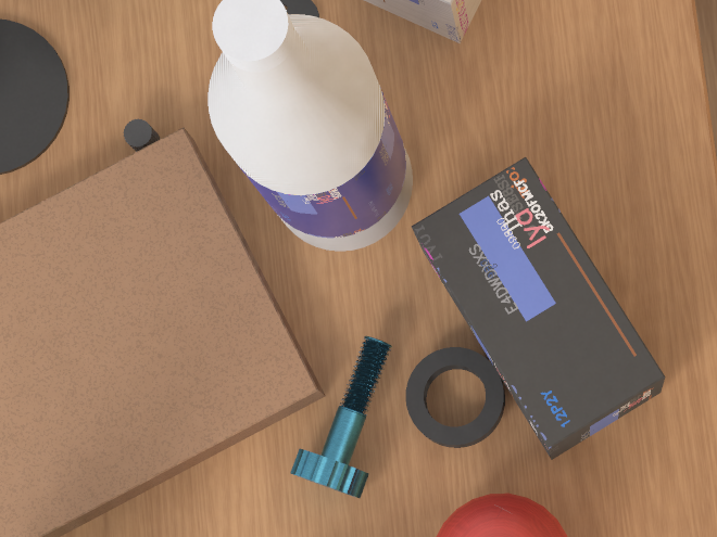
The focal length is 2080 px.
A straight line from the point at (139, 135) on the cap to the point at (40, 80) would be 3 inches long.
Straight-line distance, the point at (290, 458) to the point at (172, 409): 3 inches.
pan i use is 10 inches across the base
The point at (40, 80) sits 45 inches from the camera.
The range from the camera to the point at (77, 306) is 43 inches.
